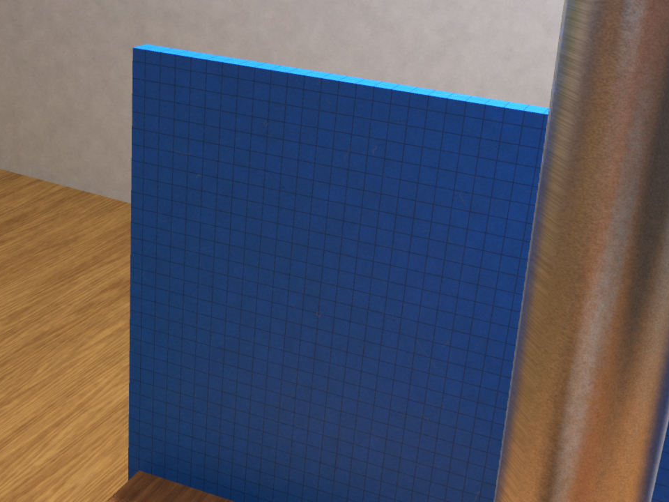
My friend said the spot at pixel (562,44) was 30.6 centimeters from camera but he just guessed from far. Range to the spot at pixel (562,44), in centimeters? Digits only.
40.5
